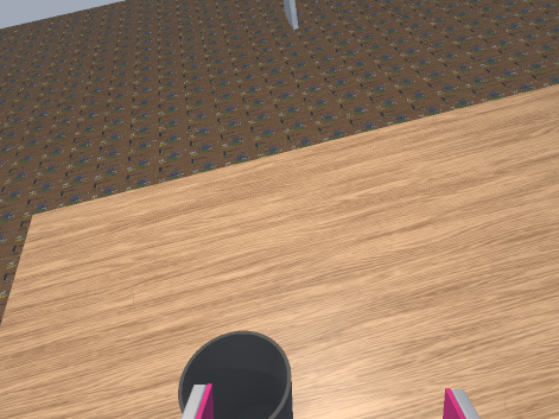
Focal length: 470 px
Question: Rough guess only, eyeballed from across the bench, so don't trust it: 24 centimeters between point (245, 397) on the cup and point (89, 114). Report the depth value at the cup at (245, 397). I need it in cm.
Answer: 44 centimeters.

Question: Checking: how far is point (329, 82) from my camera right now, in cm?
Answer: 253.1 centimeters.

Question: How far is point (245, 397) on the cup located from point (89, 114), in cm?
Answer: 258.3 centimeters.

